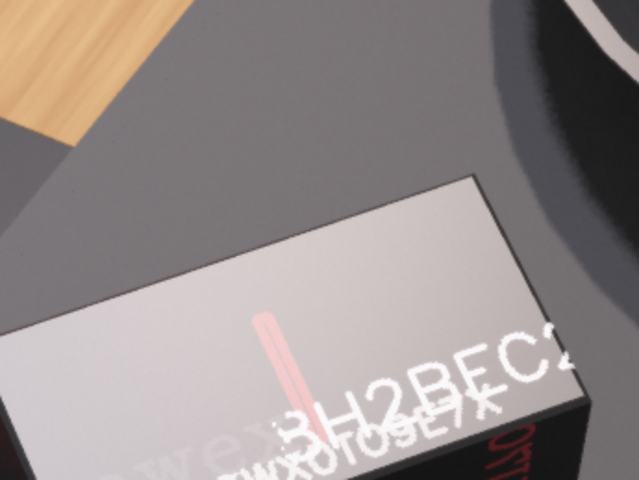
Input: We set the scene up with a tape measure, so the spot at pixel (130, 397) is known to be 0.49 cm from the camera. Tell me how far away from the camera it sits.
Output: Roughly 0.495m. The 0.49 cm figure must have the wrong number or unit.
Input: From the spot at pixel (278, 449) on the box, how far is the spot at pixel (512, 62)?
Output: Approximately 0.1m.
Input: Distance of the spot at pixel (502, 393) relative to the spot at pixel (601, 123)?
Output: Approximately 0.081m.
